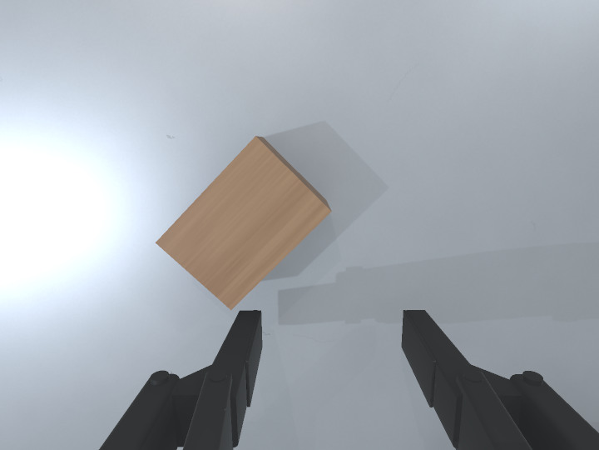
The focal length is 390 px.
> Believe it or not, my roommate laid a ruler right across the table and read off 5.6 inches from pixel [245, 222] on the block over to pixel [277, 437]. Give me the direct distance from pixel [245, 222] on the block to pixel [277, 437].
5.6 inches
